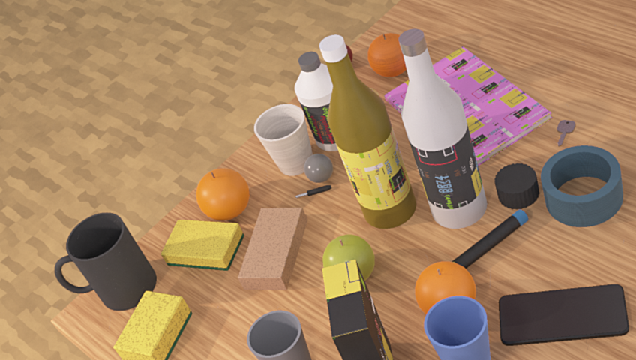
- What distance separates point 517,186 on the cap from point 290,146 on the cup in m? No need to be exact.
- Approximately 0.3m
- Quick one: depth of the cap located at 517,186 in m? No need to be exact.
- Approximately 1.3m
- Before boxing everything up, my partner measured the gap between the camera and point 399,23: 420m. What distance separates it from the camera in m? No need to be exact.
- I think there's been a mix-up: it looks like 1.7m, not 420m.
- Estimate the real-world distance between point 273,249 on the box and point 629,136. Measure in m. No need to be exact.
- Approximately 0.5m
